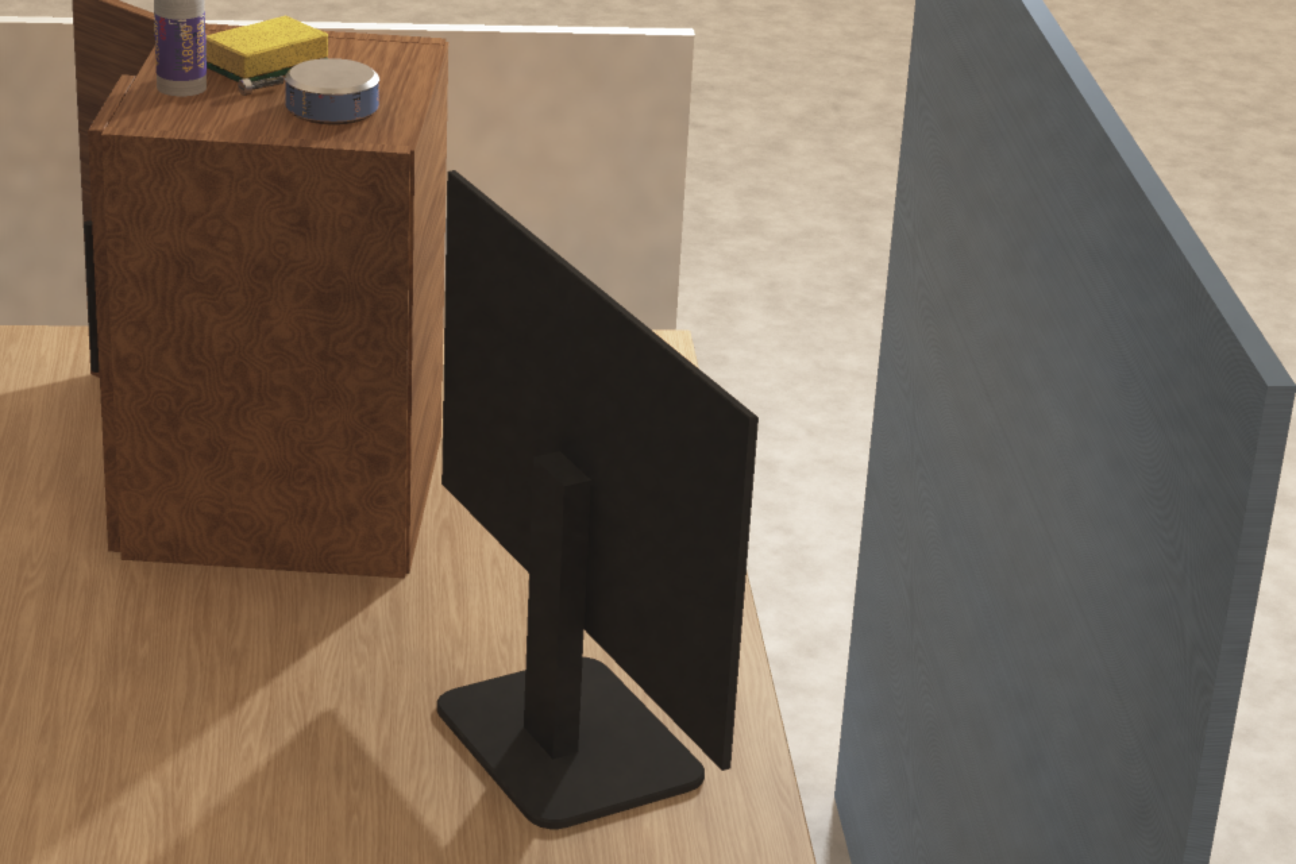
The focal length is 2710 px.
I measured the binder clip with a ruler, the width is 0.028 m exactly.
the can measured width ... 0.08 m.
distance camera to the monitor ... 2.24 m.
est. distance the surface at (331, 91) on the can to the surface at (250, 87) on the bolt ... 0.1 m.
